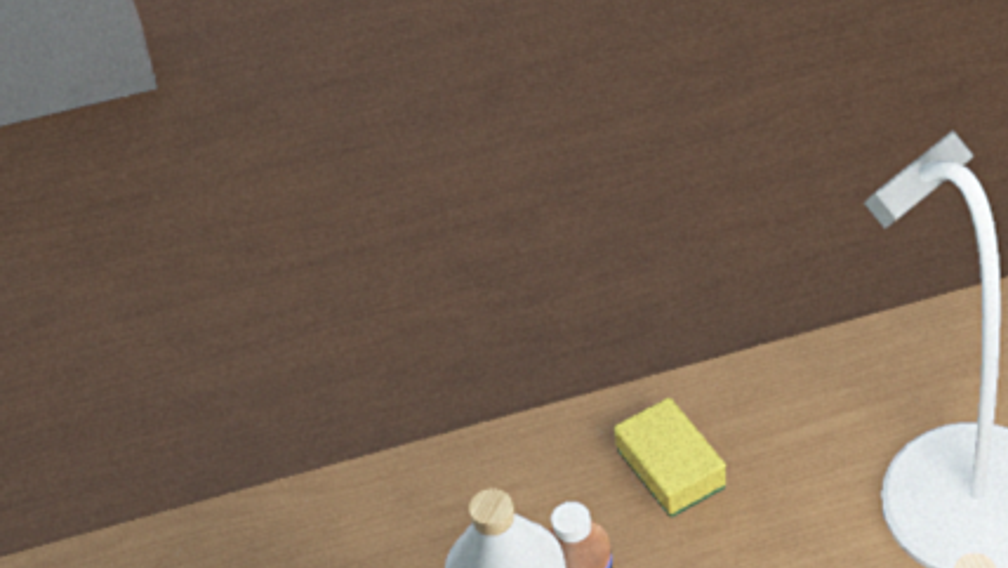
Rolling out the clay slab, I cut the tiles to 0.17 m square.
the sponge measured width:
0.07 m.
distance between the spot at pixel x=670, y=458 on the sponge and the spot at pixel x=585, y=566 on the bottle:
0.18 m.
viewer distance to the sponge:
1.72 m.
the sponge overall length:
0.1 m.
